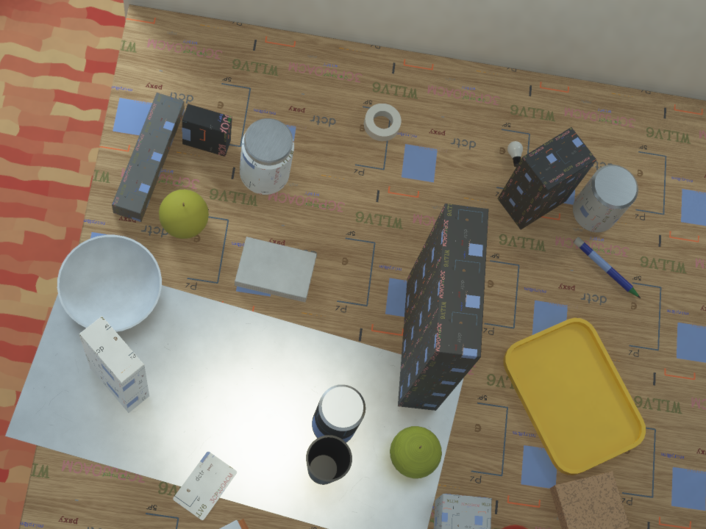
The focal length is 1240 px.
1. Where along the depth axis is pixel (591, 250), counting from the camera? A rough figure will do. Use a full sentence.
Along the camera's viewing axis, pixel (591, 250) is 2 meters out.
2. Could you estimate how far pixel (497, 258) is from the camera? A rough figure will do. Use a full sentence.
The camera is separated from pixel (497, 258) by 2 meters.
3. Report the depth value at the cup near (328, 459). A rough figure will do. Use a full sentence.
The depth at the cup near (328, 459) is 1.8 meters.
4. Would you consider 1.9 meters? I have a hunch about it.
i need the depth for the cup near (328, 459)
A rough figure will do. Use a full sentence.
The cup near (328, 459) sits 1.8 meters from the camera.
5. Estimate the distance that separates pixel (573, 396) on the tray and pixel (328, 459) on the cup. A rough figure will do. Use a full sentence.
From pixel (573, 396) on the tray to pixel (328, 459) on the cup it is 0.4 meters.
